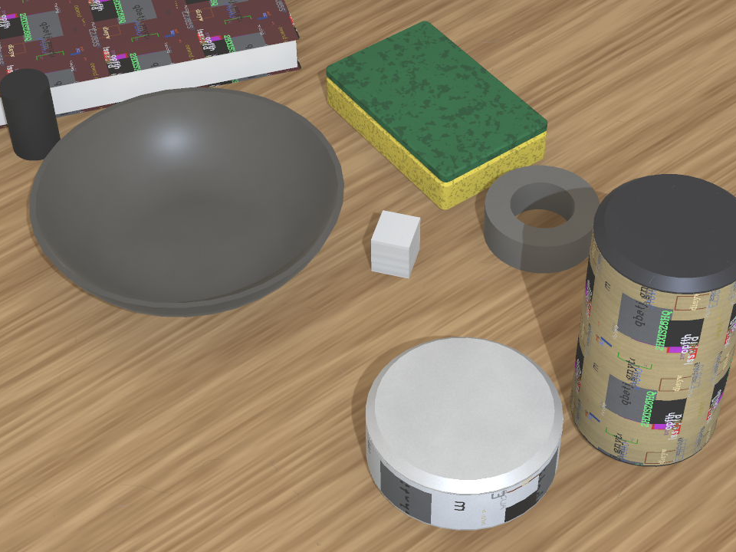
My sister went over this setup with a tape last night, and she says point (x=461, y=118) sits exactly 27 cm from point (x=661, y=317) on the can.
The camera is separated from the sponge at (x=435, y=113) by 99 cm.
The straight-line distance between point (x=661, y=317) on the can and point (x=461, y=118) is 27 cm.
